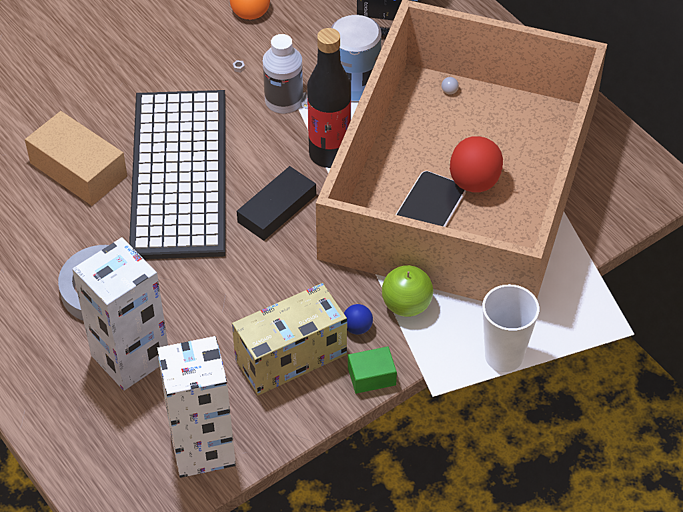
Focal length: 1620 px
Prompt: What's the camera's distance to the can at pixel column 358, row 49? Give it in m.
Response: 2.29 meters

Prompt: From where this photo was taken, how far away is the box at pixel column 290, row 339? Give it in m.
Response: 2.02 meters

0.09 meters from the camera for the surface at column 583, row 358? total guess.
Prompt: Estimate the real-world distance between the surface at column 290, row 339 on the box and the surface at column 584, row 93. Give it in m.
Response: 0.55 meters

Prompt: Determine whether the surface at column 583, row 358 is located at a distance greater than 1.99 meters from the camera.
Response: yes

